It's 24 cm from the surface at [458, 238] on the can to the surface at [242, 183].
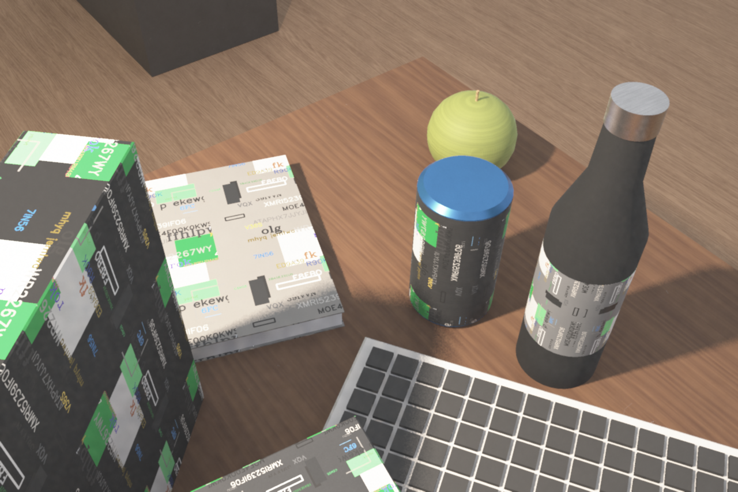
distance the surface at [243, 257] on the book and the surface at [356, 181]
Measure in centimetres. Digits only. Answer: 15
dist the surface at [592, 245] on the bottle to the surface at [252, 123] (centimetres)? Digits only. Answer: 175
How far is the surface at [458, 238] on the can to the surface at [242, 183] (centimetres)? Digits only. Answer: 24
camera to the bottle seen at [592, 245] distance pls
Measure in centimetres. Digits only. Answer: 44
